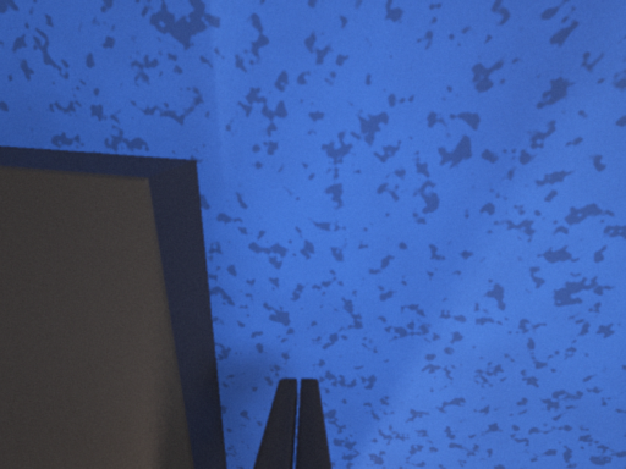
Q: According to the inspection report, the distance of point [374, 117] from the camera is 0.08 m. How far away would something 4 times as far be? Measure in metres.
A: 0.32 m
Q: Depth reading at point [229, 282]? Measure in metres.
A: 0.106 m
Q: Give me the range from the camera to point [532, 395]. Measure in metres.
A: 0.103 m
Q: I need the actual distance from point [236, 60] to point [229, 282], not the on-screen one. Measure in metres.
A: 0.063 m
